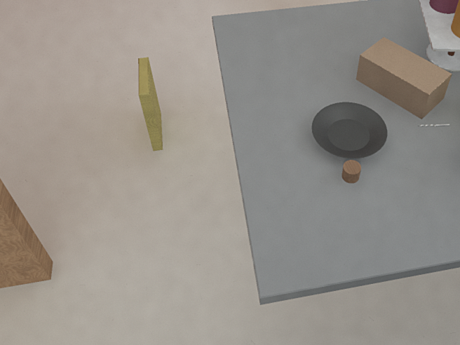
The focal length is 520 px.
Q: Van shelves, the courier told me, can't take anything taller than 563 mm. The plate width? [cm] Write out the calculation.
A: Distance ≈ 109.7 cm
Edges: (312, 130), (386, 130)
Size in the image = 386 - 312 = 74 px
Real size = distance · size in the image / focal length = 109.7 · 74 / 520 = 15.6 cm
